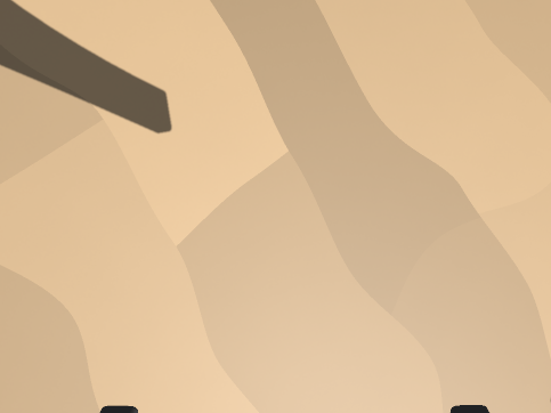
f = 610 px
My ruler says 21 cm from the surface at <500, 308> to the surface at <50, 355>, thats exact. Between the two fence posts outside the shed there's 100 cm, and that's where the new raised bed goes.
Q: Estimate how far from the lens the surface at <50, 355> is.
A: Depth: 25.4 cm.
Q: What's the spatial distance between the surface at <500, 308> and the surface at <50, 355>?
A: Straight line: 21 cm.
